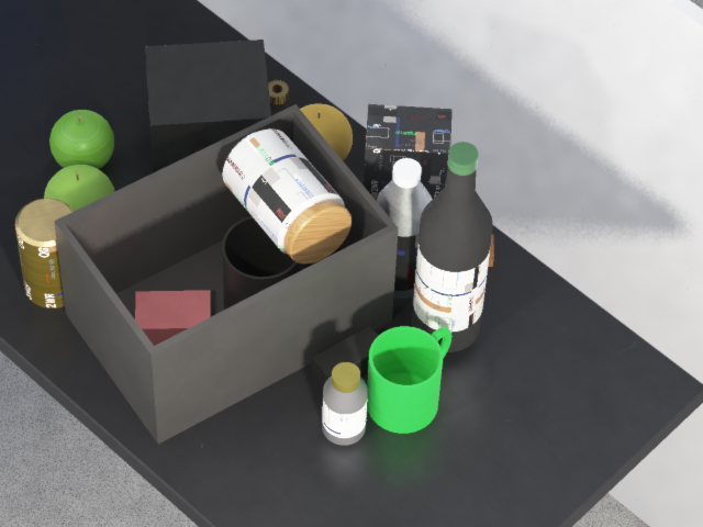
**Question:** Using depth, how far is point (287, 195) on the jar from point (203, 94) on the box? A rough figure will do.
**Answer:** Just about 0.3 metres.

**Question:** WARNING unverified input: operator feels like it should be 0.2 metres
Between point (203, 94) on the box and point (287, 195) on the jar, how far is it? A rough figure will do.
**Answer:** Somewhere around 0.3 metres.

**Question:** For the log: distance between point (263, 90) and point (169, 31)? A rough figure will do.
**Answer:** 0.2 metres

